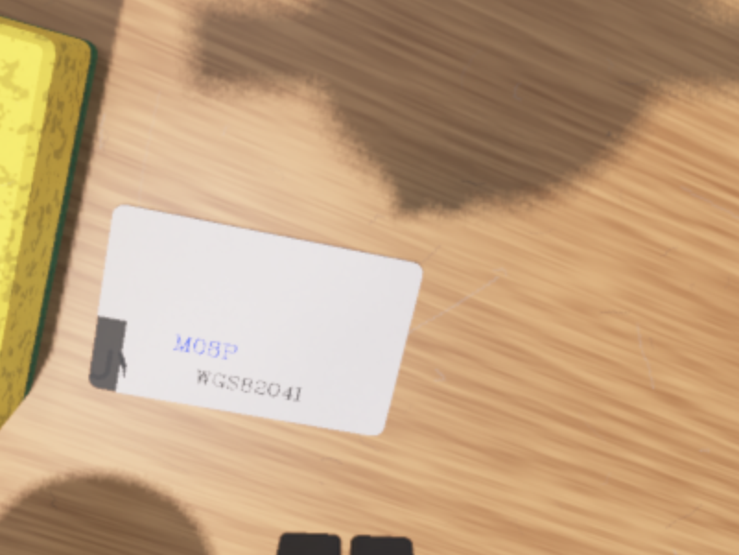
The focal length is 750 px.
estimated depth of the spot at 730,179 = 21 cm
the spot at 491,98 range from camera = 20 cm
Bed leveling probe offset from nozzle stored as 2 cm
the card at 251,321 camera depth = 21 cm
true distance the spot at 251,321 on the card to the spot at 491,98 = 9 cm
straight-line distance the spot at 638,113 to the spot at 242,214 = 11 cm
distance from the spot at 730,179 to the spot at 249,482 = 16 cm
